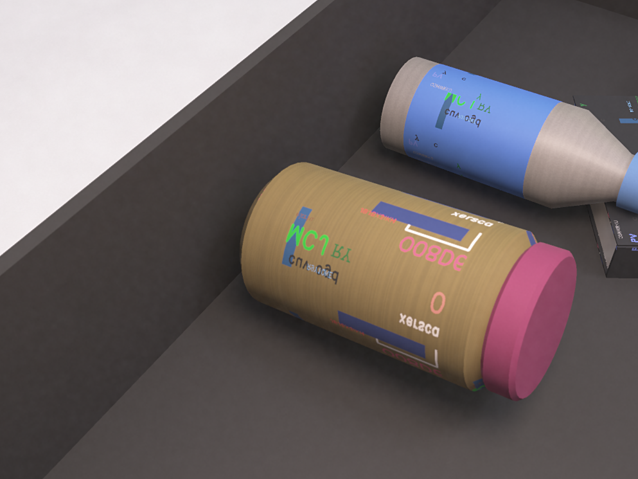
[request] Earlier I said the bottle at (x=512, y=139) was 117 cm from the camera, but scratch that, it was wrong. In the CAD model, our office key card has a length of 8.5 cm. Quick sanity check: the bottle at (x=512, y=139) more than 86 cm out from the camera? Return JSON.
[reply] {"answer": false}
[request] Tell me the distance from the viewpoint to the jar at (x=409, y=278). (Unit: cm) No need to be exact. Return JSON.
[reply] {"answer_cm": 34}
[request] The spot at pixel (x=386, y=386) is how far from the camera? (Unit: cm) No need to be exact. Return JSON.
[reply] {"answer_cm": 40}
